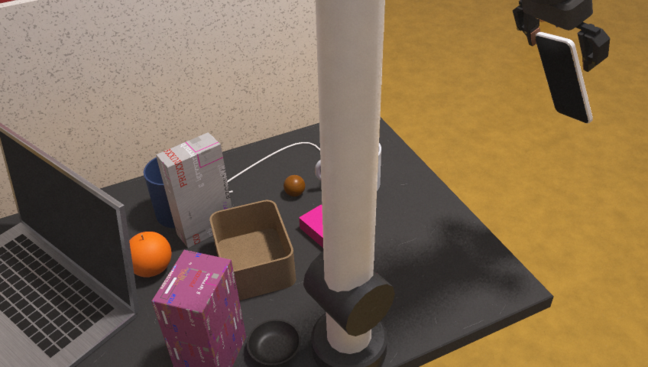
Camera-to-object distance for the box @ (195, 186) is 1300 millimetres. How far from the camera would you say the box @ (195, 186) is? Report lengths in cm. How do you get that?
Distance from the camera ≈ 130.0 cm (from the question)
No estimate is needed, so the answer is 130.0 cm.
